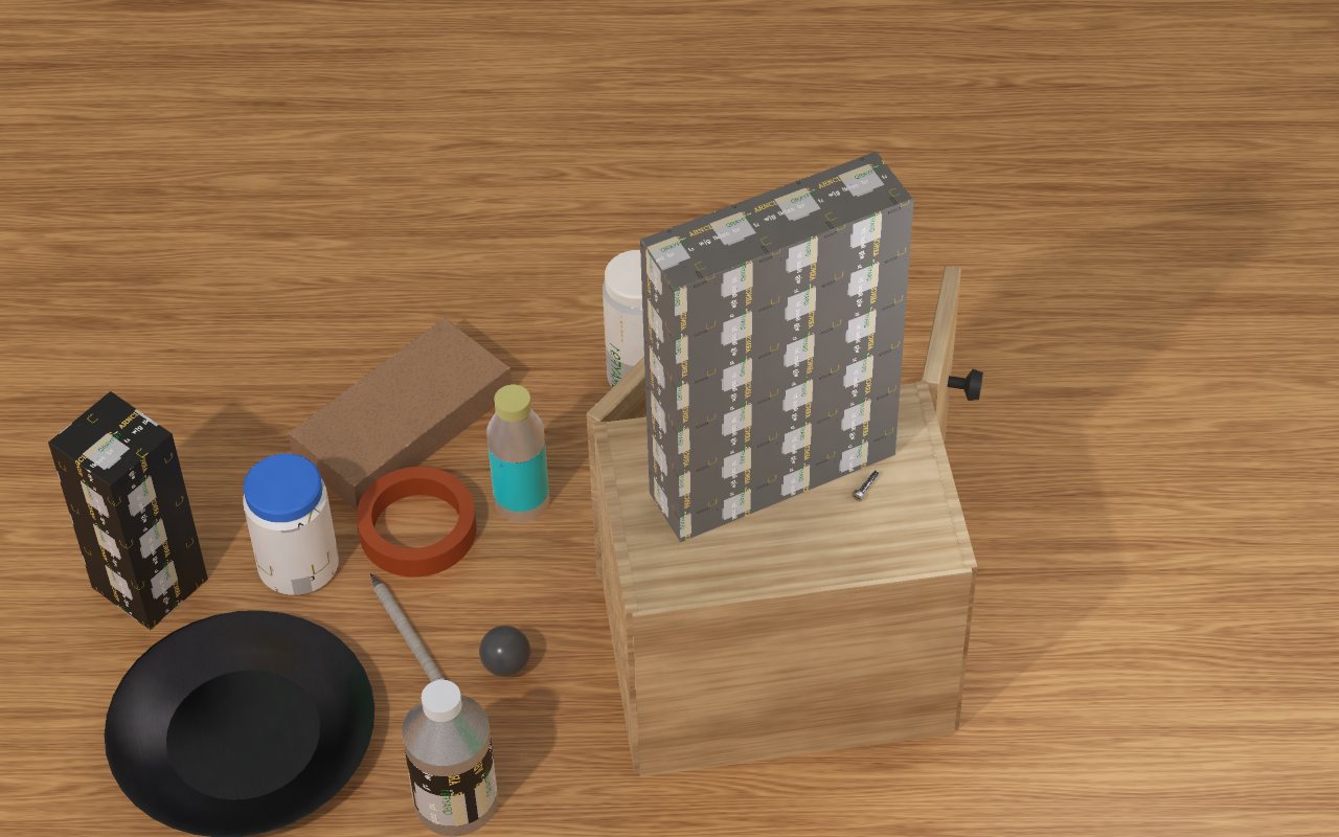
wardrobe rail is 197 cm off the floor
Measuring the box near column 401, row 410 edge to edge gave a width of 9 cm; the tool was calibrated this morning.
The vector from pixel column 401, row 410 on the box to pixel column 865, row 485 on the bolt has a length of 48 cm.
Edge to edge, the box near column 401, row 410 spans 9 cm.
